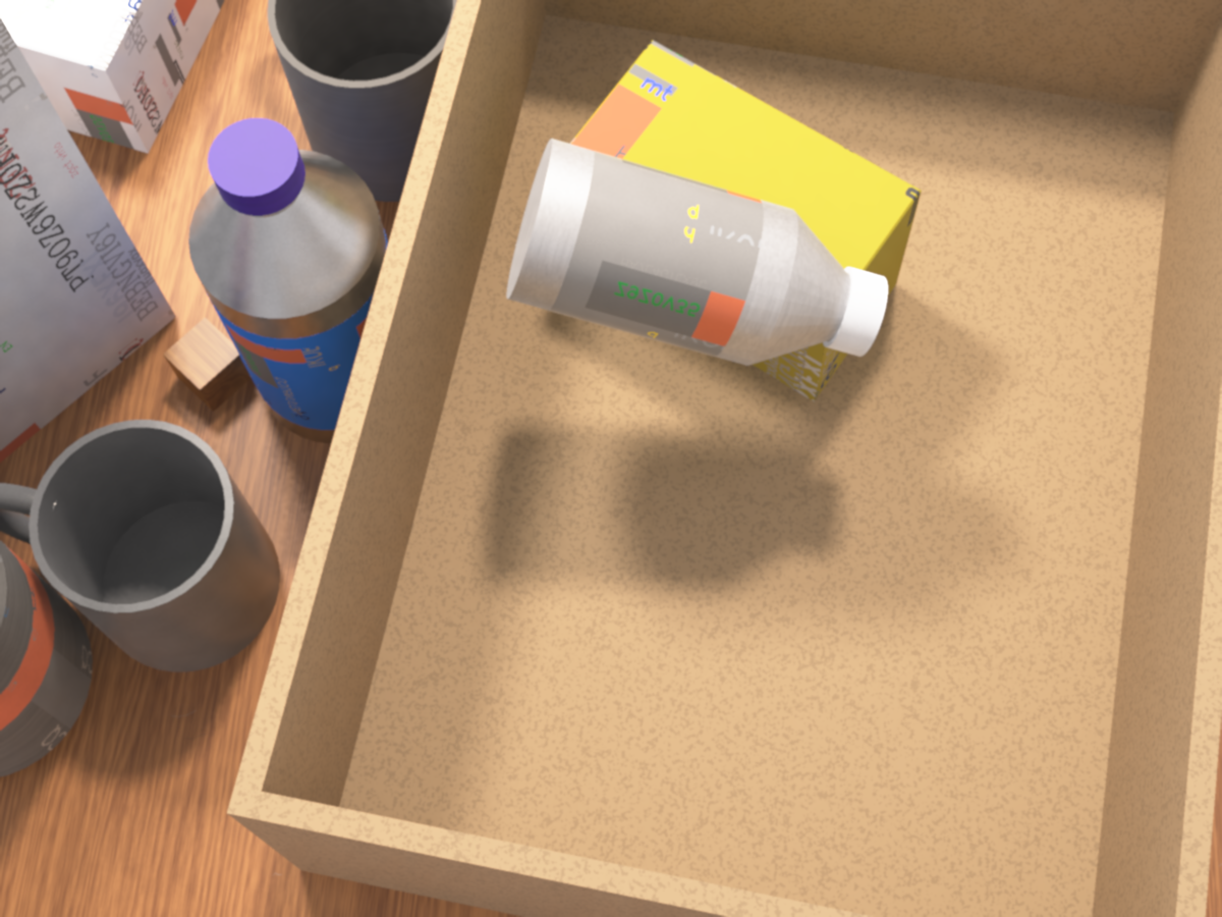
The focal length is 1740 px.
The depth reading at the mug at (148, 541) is 0.703 meters.
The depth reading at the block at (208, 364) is 0.71 meters.
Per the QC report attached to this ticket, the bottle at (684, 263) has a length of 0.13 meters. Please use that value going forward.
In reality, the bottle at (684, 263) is 0.056 meters wide.
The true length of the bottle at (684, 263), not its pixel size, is 0.13 meters.
